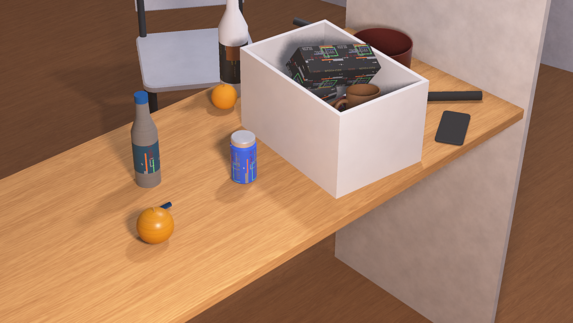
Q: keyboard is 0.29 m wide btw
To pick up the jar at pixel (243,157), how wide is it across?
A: 0.06 m
